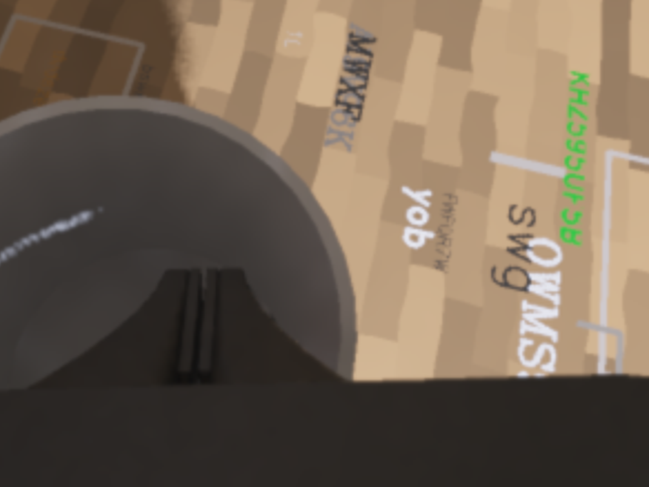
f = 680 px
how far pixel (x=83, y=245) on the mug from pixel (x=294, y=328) 7 centimeters.
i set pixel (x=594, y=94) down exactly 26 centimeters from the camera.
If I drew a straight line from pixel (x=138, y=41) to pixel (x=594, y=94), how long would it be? 17 centimeters.
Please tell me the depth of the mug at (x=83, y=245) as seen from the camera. 19 centimeters.
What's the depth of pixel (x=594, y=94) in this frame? 26 centimeters.
